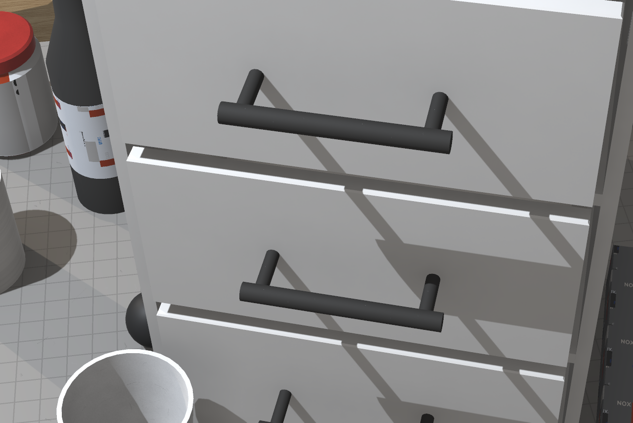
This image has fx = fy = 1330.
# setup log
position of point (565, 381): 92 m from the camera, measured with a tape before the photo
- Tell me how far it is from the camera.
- About 92 centimetres, going by the photo. Is 92 m a typo?
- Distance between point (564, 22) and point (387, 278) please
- 21 centimetres
